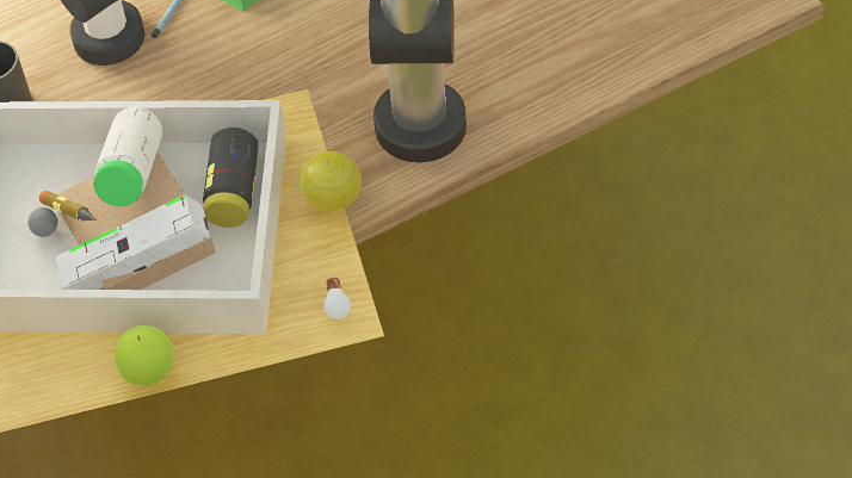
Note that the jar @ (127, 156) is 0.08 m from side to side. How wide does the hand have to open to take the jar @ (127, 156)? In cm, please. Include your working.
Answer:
True size ≈ 8.0 cm (from the question)
No estimate is needed, so the answer is 8.0 cm.
